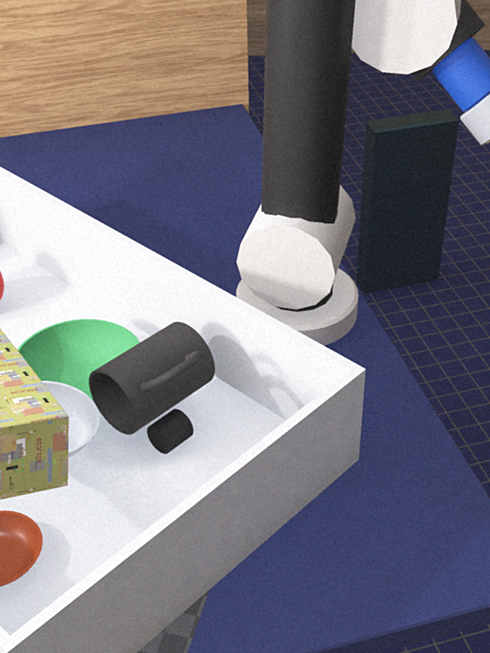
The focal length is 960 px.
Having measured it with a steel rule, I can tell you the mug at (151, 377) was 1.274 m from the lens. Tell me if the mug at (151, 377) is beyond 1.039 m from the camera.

yes

